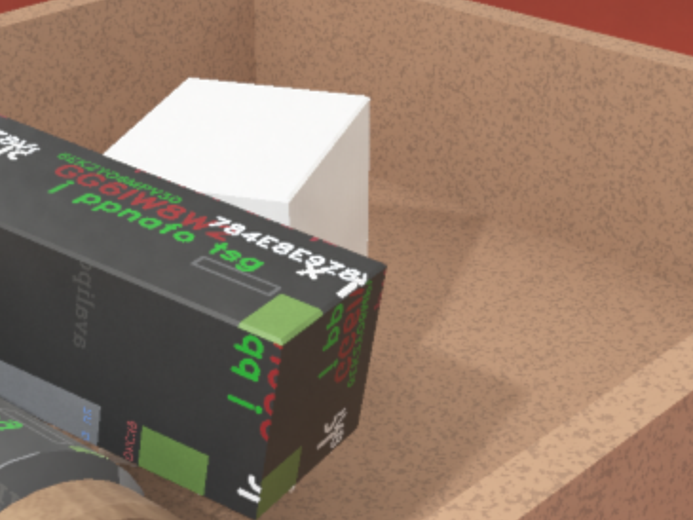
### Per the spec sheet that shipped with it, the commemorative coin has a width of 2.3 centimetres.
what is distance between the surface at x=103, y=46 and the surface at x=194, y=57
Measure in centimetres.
4.5 centimeters

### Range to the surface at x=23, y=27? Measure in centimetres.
51.9 centimeters

